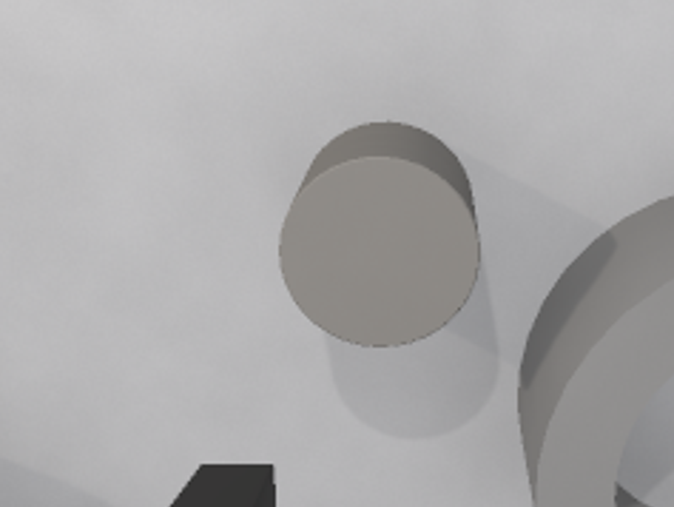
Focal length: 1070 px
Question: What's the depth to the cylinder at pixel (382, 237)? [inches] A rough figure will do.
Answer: about 8 in

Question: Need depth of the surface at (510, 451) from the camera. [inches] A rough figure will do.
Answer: about 11 in

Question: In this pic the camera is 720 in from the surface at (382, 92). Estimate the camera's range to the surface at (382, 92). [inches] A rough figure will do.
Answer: That 720 in doesn't fit this picture. I'd estimate 10 in.

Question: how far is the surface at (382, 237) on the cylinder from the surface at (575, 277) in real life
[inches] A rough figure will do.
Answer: about 2 in

